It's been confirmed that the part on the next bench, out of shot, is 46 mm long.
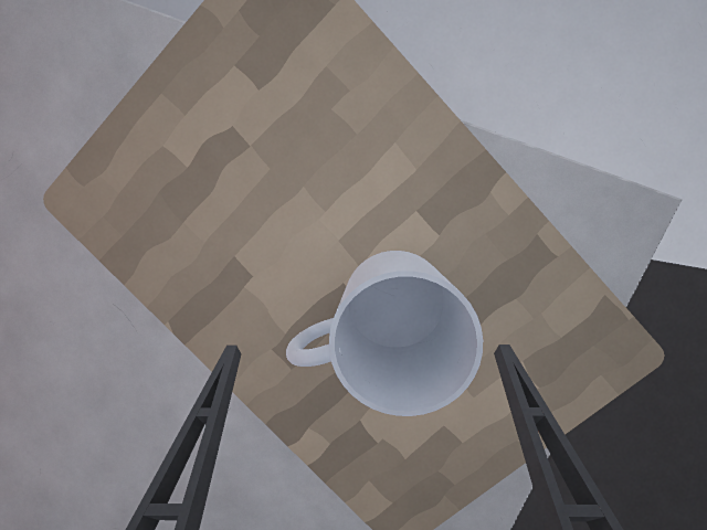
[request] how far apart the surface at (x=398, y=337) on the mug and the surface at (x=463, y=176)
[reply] ~134 mm
